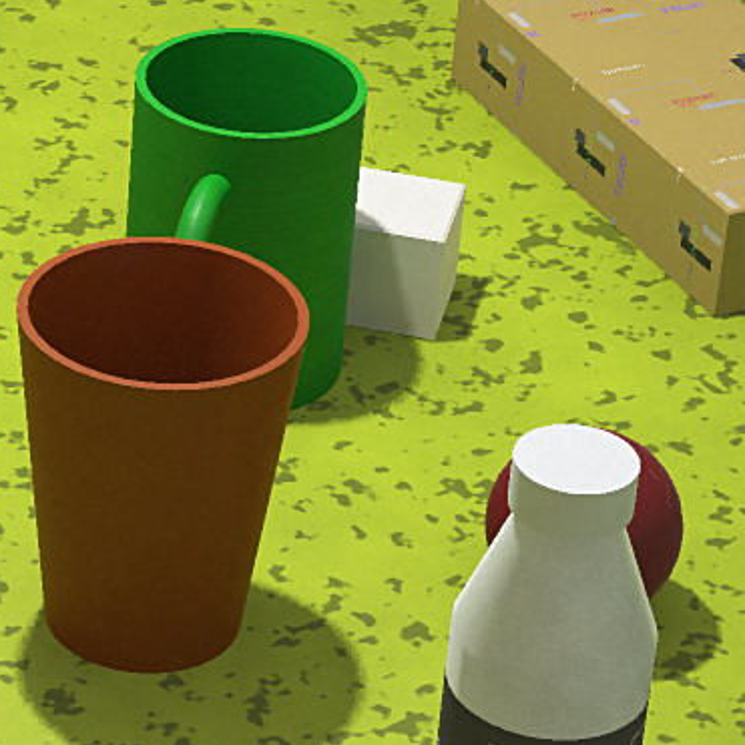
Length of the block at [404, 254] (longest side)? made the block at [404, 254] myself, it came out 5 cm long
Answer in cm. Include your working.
Actual size ≈ 5.0 cm, as given
No estimate is needed, so the answer is 5.0 cm.
